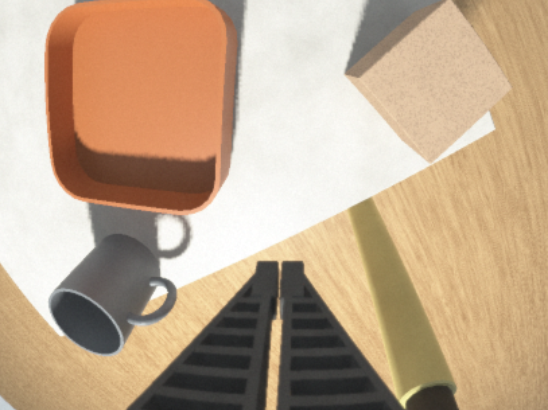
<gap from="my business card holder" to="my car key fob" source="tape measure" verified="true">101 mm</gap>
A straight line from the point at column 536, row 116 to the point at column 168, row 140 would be 1468 mm long.
